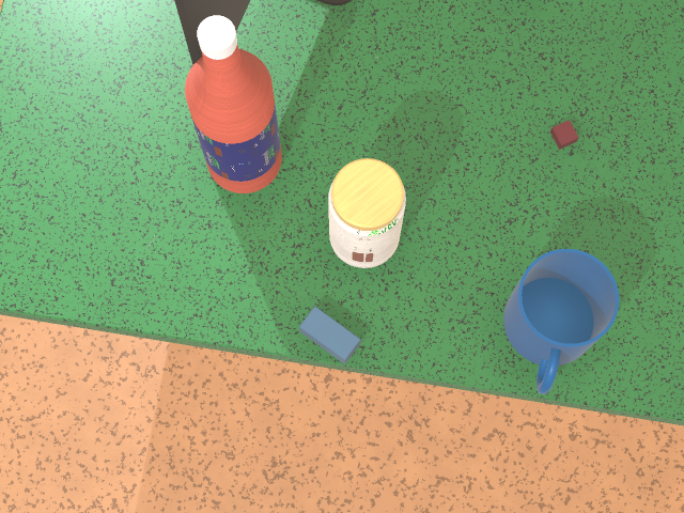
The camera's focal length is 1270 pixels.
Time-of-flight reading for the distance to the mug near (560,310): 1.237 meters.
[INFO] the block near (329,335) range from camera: 1.208 meters
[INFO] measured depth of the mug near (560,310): 1.237 meters
